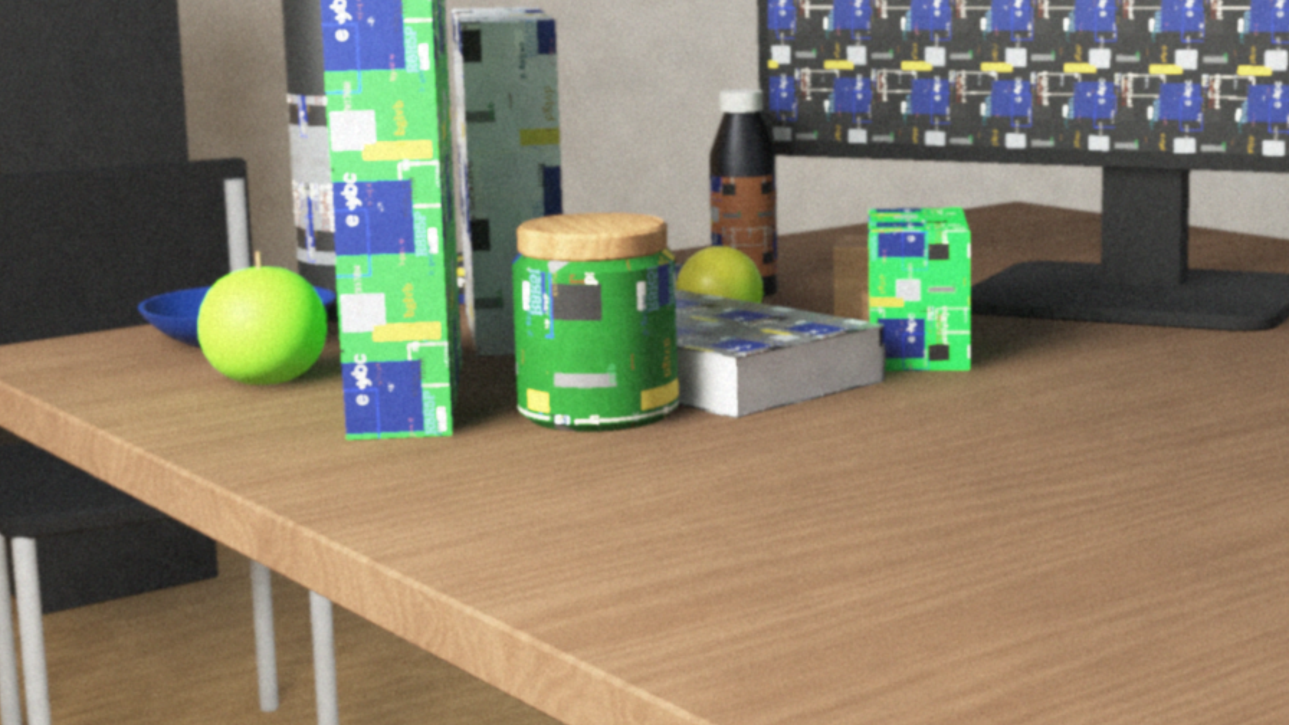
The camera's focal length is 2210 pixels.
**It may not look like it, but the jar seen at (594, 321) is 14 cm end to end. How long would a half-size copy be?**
That would be 7 cm.

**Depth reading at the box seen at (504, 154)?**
The depth is 158 cm.

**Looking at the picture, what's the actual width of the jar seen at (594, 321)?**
10 cm

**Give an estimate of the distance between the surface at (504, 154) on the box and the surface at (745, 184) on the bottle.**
27.3 cm

